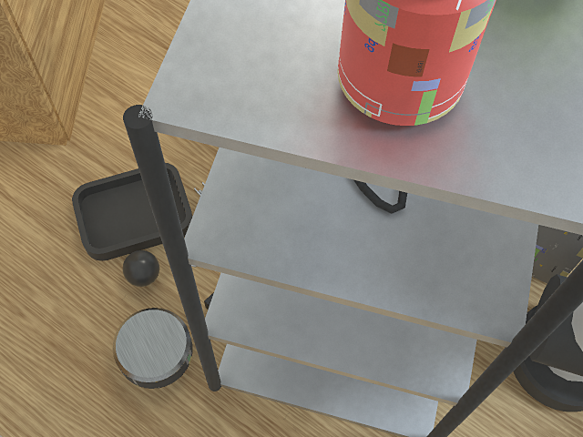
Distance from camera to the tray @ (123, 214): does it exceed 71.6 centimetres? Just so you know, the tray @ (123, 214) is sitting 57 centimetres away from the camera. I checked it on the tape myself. No
